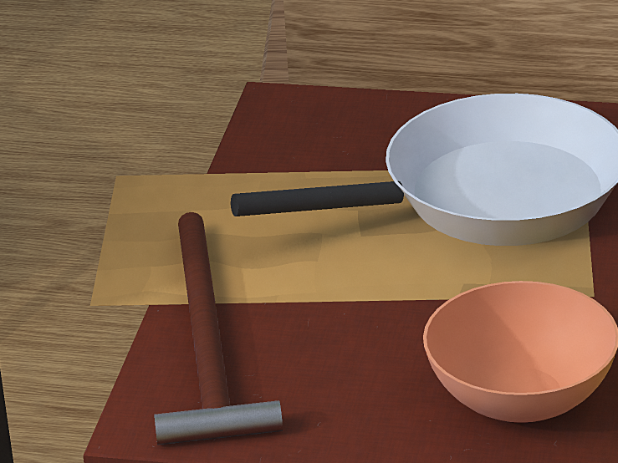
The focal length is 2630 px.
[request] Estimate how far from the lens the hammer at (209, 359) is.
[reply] 2.36 meters
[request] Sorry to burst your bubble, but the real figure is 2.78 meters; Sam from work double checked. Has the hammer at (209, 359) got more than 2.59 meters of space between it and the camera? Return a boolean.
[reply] true
